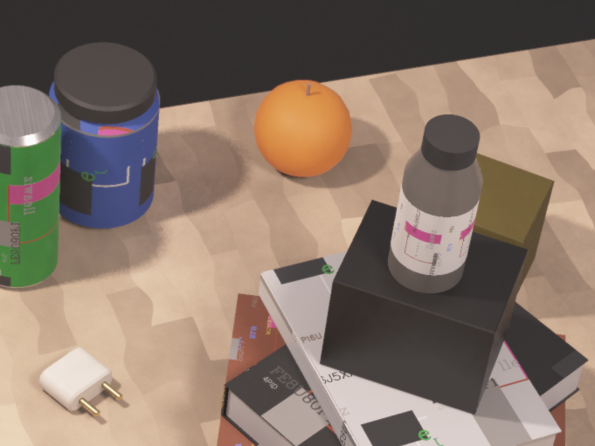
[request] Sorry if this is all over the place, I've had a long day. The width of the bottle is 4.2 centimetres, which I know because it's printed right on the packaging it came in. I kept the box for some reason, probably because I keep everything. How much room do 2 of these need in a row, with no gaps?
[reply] That comes to 8.4 centimetres.
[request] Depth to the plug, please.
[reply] The depth is 134.6 centimetres.
